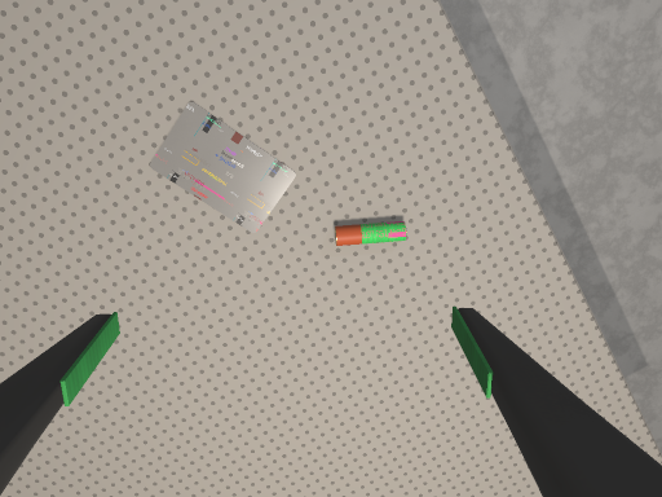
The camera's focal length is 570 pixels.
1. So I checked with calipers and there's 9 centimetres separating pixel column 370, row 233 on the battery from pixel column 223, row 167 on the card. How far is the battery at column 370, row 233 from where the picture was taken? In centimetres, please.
33 centimetres
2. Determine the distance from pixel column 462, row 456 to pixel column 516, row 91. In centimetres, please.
59 centimetres
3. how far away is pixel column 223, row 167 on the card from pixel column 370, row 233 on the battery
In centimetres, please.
9 centimetres
